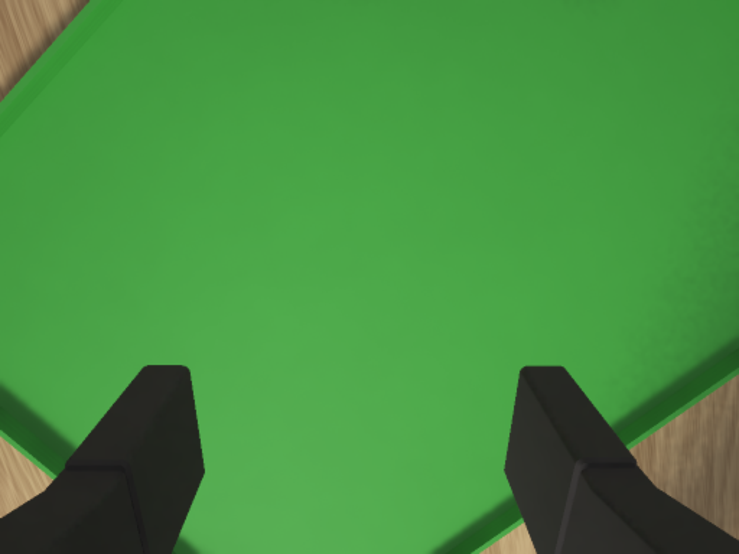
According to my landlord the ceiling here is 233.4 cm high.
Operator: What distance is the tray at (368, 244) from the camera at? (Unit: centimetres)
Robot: Maybe 16.8 cm.
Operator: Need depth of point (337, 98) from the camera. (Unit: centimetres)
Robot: Roughly 15.6 cm from the viewpoint.
